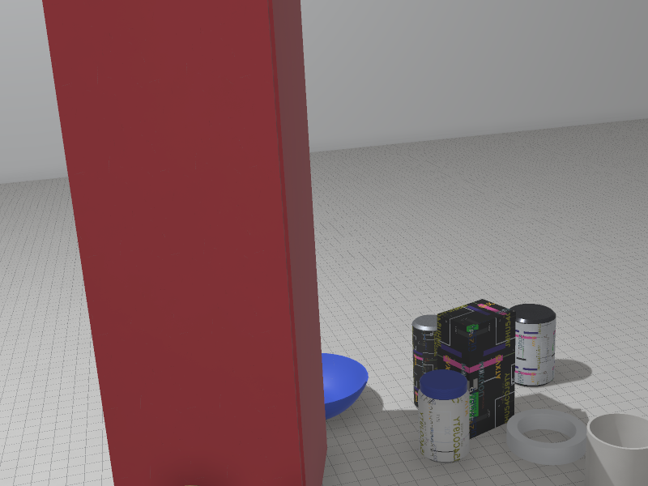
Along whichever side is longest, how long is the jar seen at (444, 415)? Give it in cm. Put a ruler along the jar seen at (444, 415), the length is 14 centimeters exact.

14 centimetres

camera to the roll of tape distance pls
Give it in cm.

roughly 123.6 centimetres

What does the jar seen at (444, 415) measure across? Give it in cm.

roughly 7.5 centimetres

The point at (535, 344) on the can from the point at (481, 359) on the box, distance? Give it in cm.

roughly 19.9 centimetres

